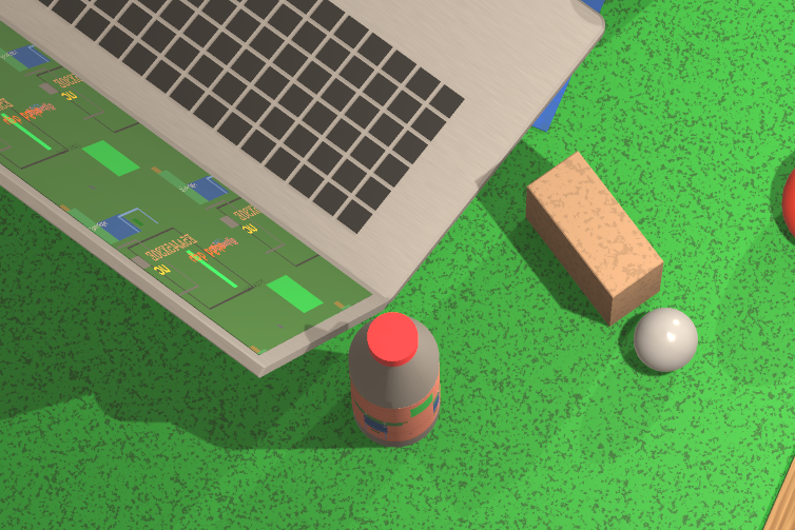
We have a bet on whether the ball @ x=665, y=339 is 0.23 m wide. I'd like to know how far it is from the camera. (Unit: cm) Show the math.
Real size ≈ 3.9 cm
Endpoints: (634, 339), (697, 339)
Apparent size = 697 − 634 = 63 px
Focal length ≈ 5020 px
Distance = focal length × real size ÷ apparent size = 5020 × 3.9 ÷ 63 = 310.8 cm
